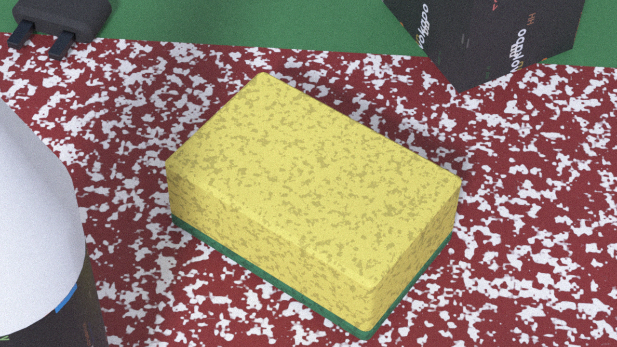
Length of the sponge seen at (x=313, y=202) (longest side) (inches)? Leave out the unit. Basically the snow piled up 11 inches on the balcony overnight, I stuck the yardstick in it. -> 4.4
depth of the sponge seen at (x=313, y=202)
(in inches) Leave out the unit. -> 18.4
